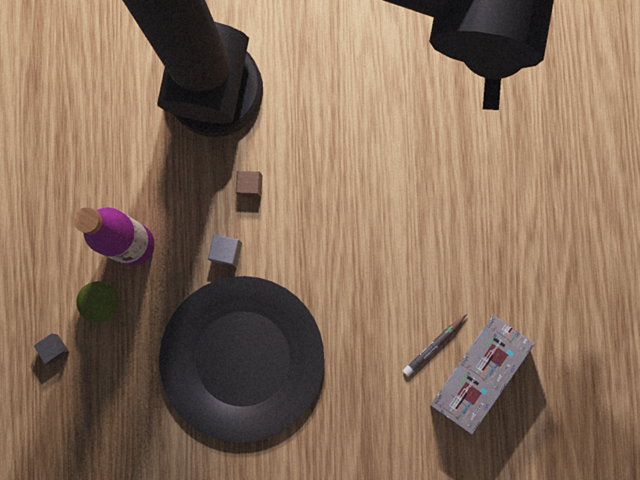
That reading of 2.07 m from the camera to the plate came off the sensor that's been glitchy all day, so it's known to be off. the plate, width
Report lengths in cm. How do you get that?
Distance from the camera: about 155.7 cm
Edges: (159, 359), (323, 359)
Apparent size = 323 - 159 = 164 px
Focal length: about 1150 px
True size = distance from the camera * apparent size / focal length = 155.7 * 164 / 1150 = 22.2 cm
